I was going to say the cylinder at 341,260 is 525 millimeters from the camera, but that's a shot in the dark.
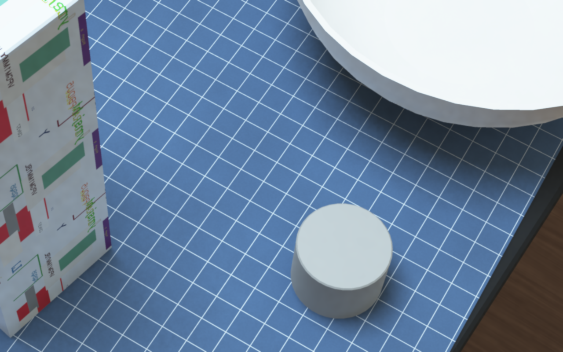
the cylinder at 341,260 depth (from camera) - 507 millimeters
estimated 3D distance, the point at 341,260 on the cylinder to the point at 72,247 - 113 millimeters
